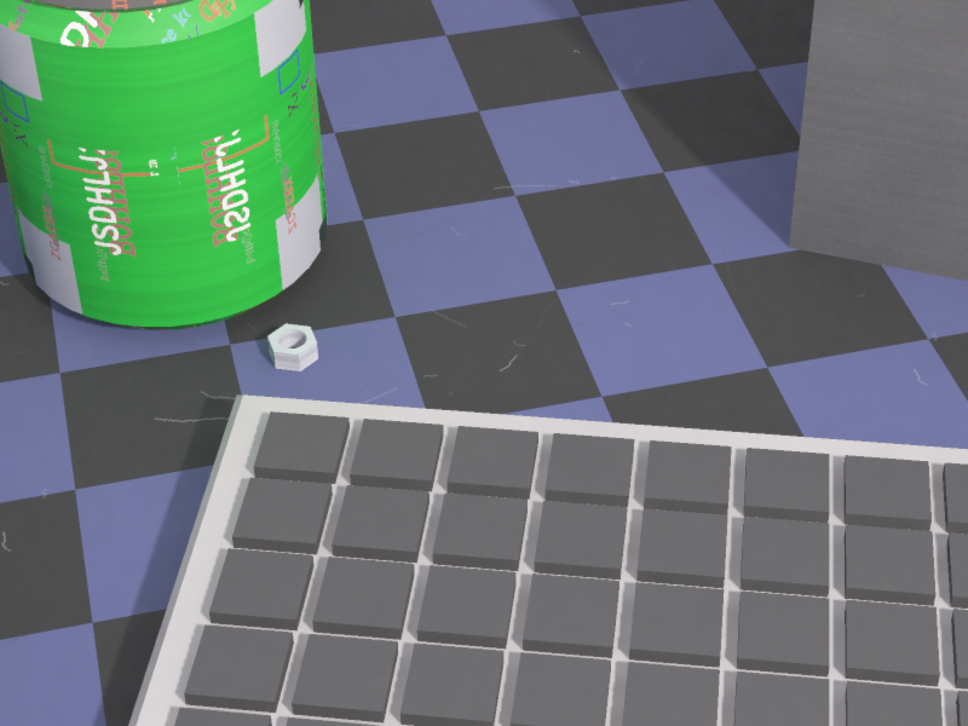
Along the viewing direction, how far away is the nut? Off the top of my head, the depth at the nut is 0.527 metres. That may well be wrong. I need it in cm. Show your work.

Physical size ≈ 1.0 cm
Edges: (269, 350), (316, 345)
Apparent size = √((316 − 269)² + (350 − 345)²) = 47 px
Focal length ≈ 2030 px
Depth = focal length × physical size / apparent size = 2030 × 1.0 / 47 = 43.2 cm
